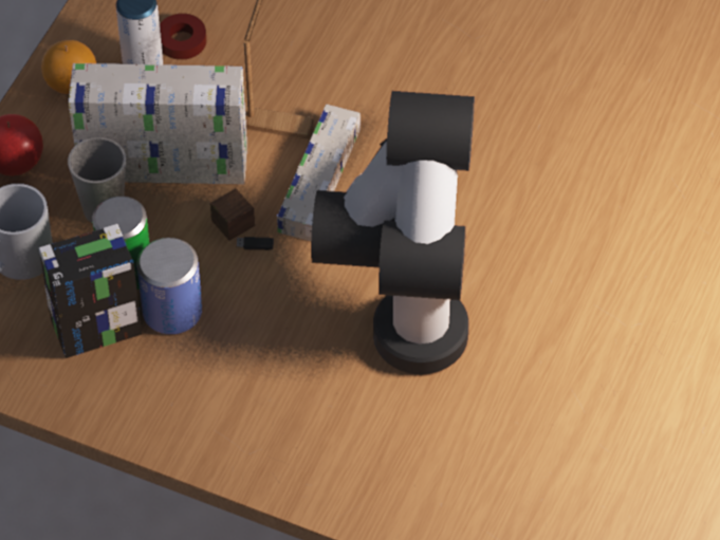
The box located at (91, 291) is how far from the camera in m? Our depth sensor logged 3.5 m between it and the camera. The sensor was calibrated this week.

3.5 m

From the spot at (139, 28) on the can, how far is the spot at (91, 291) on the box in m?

0.43 m

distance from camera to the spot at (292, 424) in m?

3.54 m

